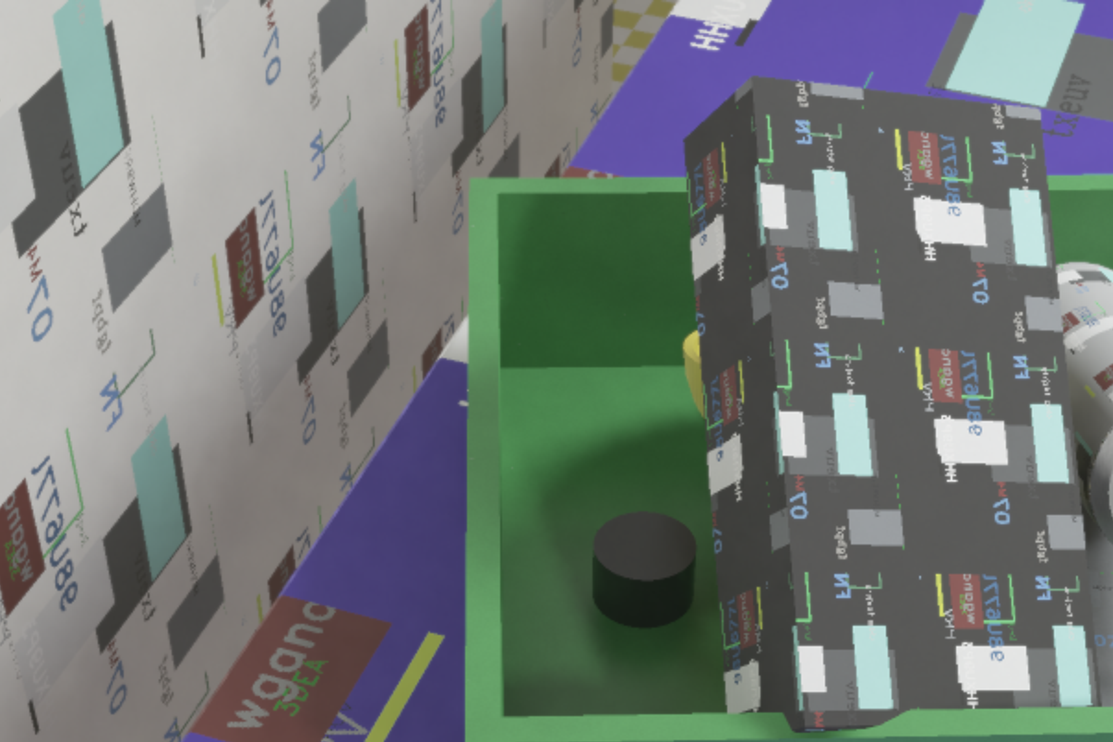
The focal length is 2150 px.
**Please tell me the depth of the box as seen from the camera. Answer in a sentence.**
Seen from the camera, the box lies at a depth of 55.9 cm.

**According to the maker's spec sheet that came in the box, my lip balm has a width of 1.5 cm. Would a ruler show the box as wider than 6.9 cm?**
Yes

